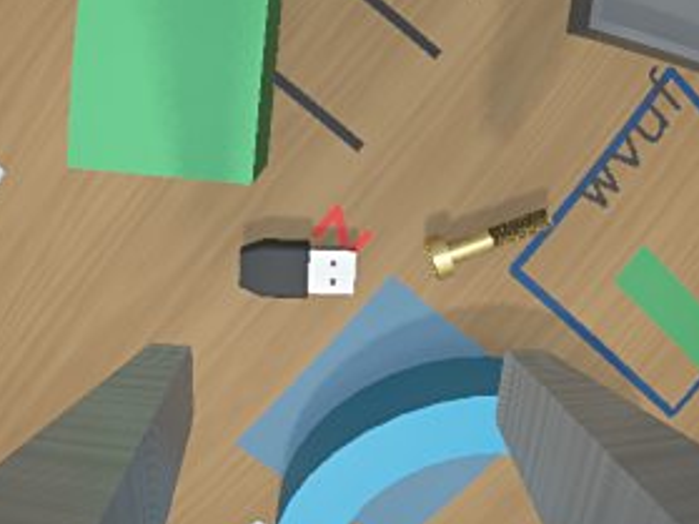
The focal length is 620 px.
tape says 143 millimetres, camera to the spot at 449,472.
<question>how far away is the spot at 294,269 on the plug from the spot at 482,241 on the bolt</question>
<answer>I get 37 millimetres.</answer>
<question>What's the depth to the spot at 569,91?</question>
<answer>121 millimetres.</answer>
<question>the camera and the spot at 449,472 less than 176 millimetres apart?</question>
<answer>yes</answer>
